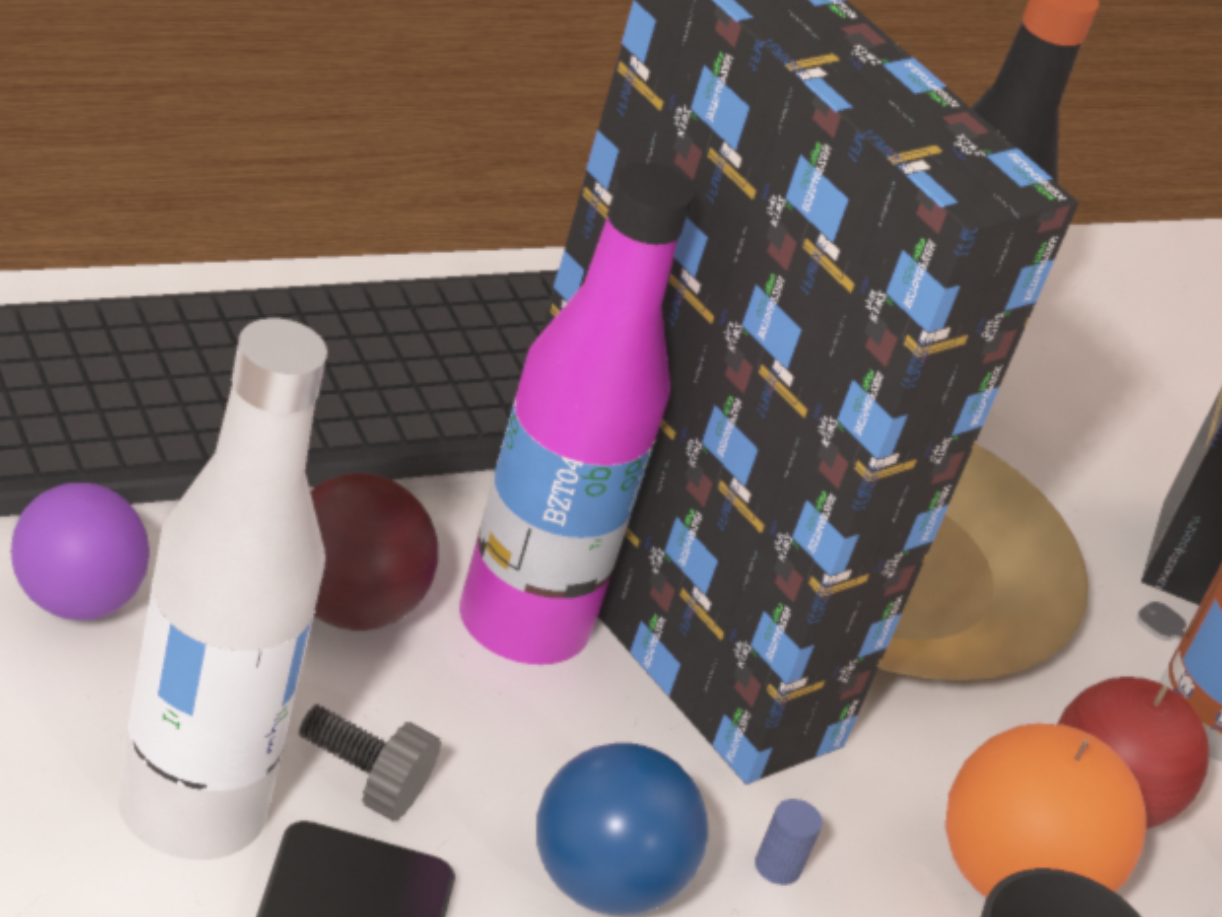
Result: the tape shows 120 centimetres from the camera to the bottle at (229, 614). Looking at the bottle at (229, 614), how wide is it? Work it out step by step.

Distance from the camera ~ 120.0 cm (given)
Edges: (155, 573), (313, 604)
Size in the image = sqrt((313 - 155)**2 + (604 - 573)**2) = 161 px
Focal length ~ 2730 px
True size = distance from the camera * size in the image / focal length = 120.0 * 161 / 2730 = 7.1 cm
